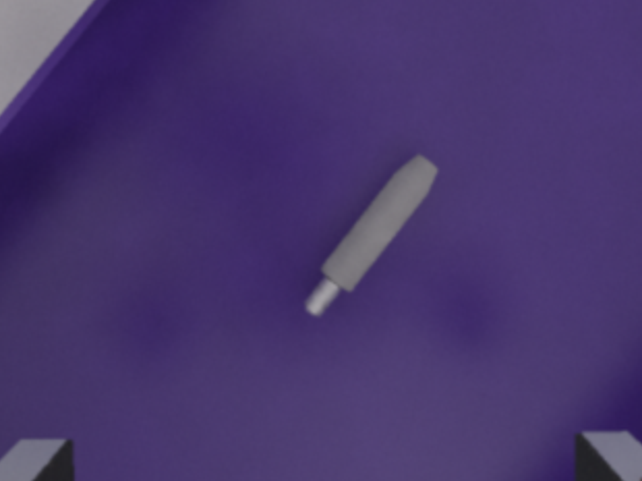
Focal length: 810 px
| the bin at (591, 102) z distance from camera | 215 millimeters |
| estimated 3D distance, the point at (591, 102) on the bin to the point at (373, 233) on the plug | 69 millimeters |
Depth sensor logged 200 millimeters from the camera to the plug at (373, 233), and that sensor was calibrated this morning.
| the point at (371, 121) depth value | 205 millimeters |
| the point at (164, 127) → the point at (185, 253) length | 33 millimeters |
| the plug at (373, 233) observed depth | 200 millimeters |
